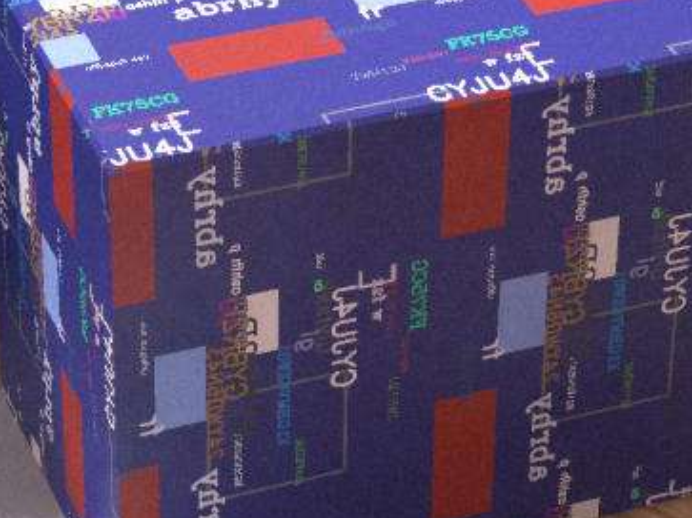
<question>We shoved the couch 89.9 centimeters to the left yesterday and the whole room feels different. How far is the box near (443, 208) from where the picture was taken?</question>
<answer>Approximately 49 centimeters.</answer>
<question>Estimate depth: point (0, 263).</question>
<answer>Approximately 54 centimeters.</answer>
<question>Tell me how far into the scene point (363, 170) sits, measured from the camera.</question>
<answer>Approximately 48.1 centimeters.</answer>
